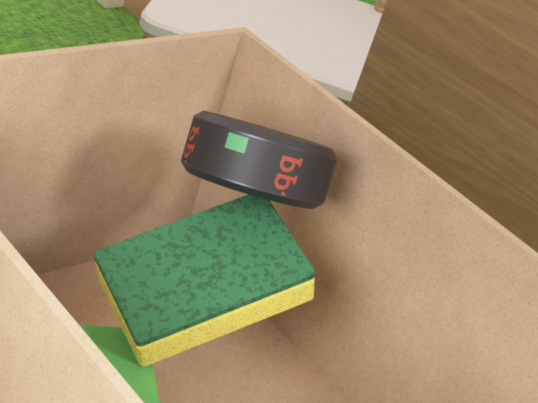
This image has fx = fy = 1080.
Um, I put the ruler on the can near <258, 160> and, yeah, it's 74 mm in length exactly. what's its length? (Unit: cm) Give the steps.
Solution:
True span = 7.4 cm (as stated)
Answer: 7.4 cm
